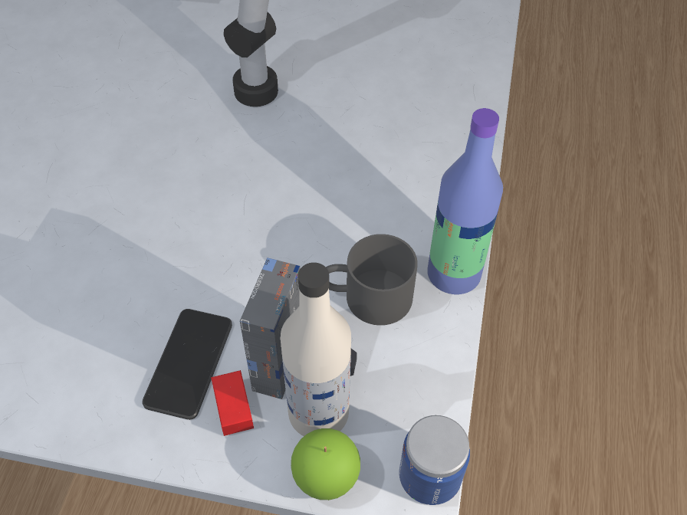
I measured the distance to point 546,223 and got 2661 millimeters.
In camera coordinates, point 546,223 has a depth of 2661 millimeters.
